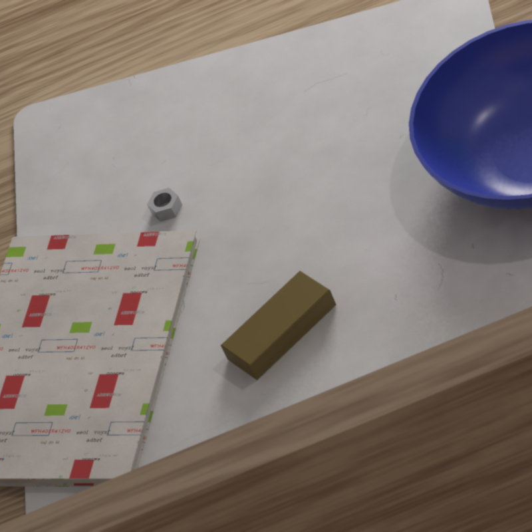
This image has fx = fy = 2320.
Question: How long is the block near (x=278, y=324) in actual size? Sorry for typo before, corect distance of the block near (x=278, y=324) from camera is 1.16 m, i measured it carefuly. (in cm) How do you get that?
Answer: Distance = 116.0 cm (as stated)
Edges: (236, 365), (320, 284)
Size in the image = sqrt((320 - 236)**2 + (365 - 284)**2) = 117 px
Real size = distance * size in the image / focal length = 116.0 * 117 / 2320 = 5.8 cm
